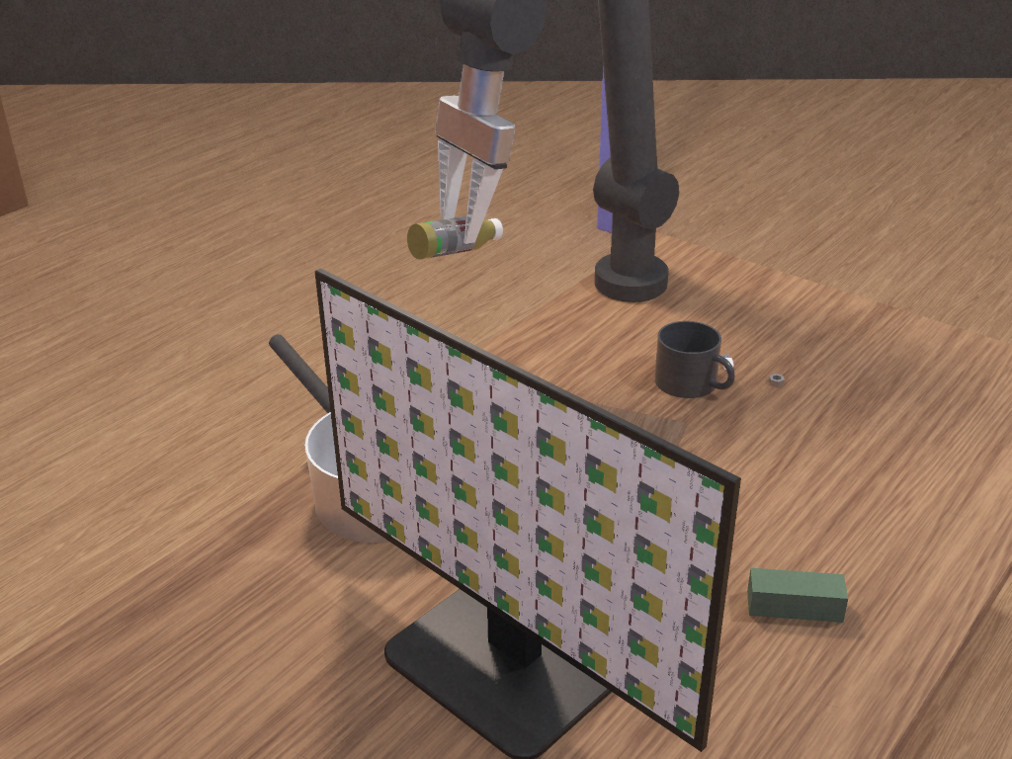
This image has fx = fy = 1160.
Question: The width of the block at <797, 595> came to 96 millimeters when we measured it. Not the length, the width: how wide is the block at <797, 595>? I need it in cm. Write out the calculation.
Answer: Physical size ≈ 9.6 cm, as given
Answer: 9.6 cm
